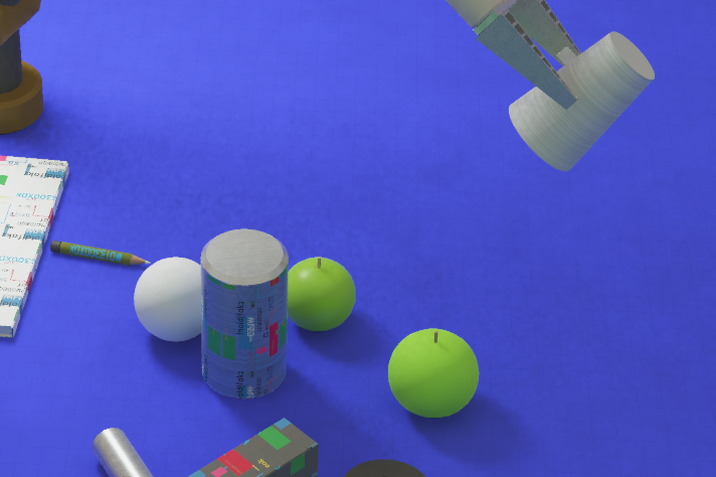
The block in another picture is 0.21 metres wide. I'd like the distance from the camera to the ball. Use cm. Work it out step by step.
Real size ~ 5.3 cm
Edges: (134, 299), (200, 299)
Size in the image = 200 - 134 = 66 px
Focal length ~ 2220 px
Depth = focal length * real size / size in the image = 2220 * 5.3 / 66 = 178.3 cm
